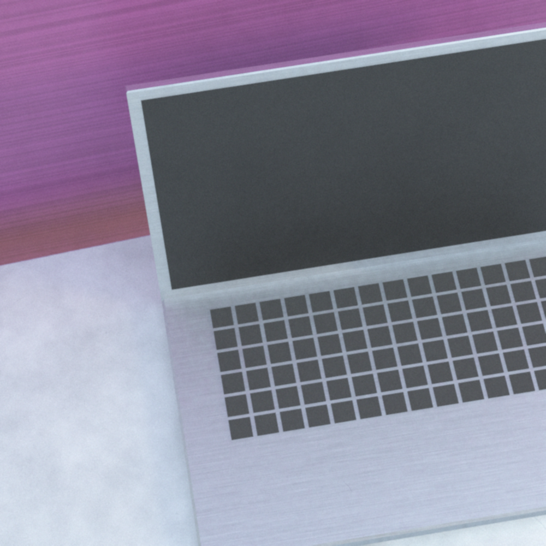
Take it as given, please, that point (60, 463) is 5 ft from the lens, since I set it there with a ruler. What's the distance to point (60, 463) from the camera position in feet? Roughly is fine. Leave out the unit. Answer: 5
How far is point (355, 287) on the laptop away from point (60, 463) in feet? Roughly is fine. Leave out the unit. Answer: 1
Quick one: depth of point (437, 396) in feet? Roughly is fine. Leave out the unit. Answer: 5
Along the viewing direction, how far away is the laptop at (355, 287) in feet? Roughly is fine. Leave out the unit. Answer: 5
